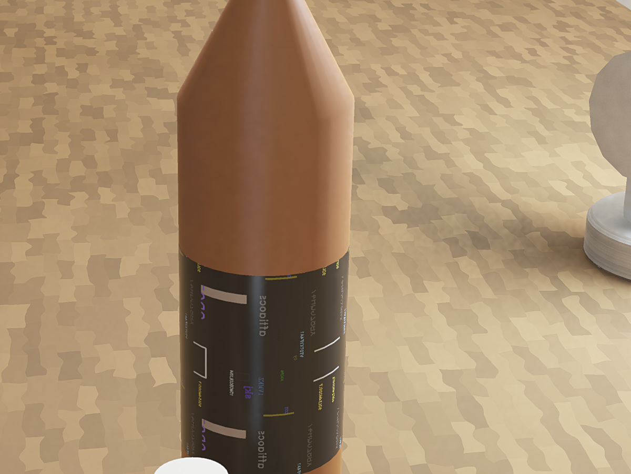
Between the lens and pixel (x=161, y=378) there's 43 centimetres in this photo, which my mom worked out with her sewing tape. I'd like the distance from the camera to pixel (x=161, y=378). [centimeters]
43 centimetres

